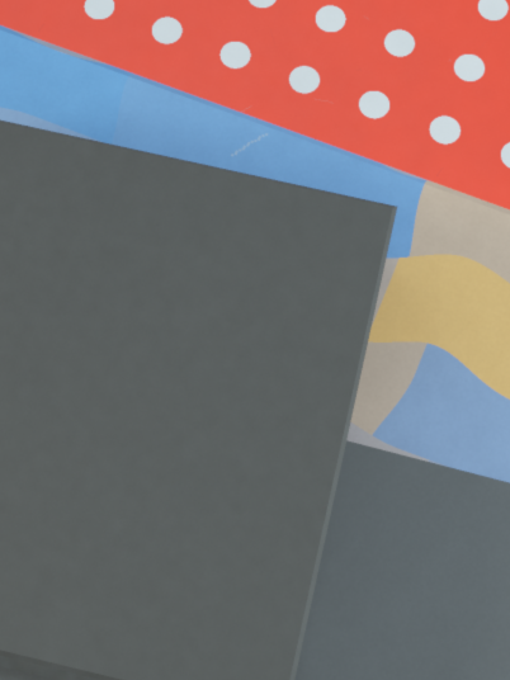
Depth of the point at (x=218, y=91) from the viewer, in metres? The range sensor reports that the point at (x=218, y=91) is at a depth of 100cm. 1 m.
